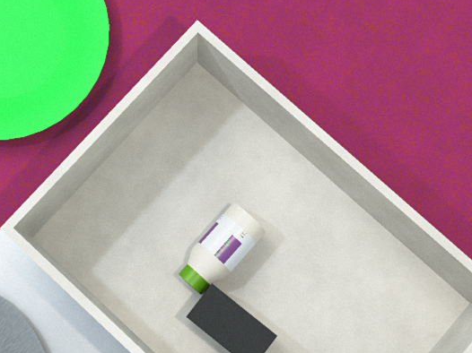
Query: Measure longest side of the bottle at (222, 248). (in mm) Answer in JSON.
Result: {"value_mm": 88}
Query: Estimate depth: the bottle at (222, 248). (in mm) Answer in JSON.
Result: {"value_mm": 980}
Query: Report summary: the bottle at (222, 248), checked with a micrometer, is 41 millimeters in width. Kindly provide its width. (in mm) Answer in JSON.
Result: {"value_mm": 41}
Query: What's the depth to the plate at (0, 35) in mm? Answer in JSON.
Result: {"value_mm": 1064}
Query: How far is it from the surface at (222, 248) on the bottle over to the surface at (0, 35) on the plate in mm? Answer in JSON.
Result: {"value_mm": 321}
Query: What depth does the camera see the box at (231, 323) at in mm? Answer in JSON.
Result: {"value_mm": 949}
